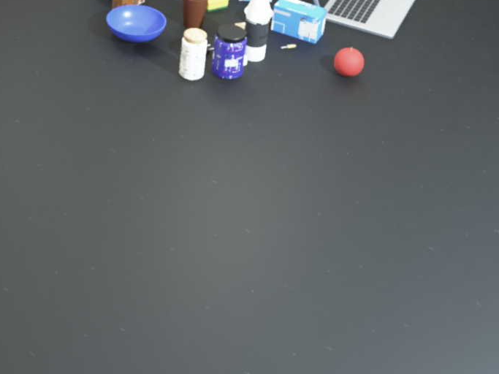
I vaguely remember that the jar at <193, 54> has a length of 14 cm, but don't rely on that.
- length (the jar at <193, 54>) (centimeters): 13
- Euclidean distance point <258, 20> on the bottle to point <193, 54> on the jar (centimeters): 20
